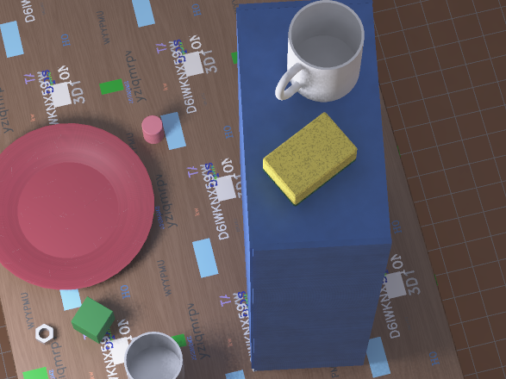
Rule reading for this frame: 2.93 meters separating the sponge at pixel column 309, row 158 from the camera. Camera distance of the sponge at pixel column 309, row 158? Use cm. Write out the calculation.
Distance ≈ 293.0 cm, as given
Answer: 293.0 cm
